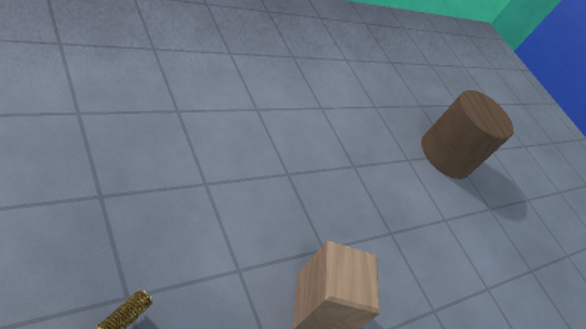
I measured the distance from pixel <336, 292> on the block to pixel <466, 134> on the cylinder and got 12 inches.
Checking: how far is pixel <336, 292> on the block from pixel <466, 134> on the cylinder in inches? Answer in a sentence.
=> As the crow flies, pixel <336, 292> on the block to pixel <466, 134> on the cylinder is 12 inches.
